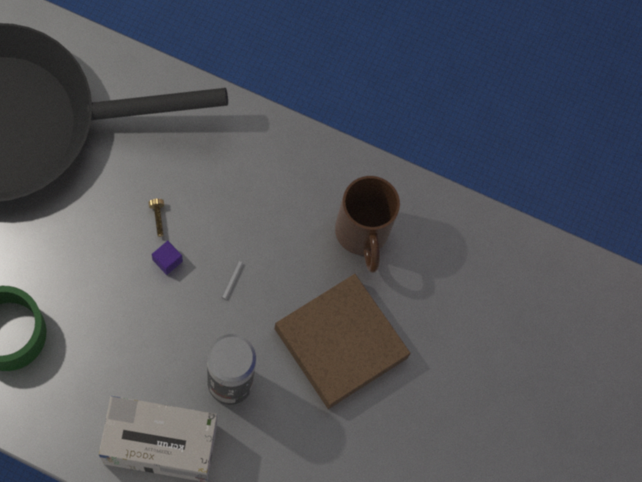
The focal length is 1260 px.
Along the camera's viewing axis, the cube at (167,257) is 1.5 metres out.
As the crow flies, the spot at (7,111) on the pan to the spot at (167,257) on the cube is 0.29 metres.
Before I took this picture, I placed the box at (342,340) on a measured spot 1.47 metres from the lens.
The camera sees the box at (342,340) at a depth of 1.47 metres.
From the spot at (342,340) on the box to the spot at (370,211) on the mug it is 0.18 metres.
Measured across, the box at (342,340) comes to 0.12 metres.
